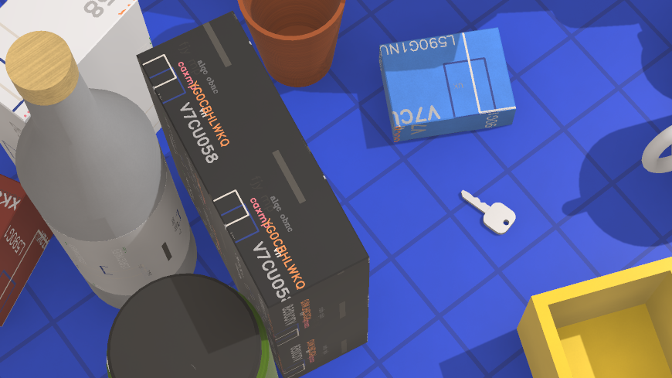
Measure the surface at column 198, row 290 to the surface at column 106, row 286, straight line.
117 mm
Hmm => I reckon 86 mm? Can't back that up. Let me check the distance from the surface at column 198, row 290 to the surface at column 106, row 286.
117 mm
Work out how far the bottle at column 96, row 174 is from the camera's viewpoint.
685 mm
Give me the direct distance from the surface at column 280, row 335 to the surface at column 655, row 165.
280 mm
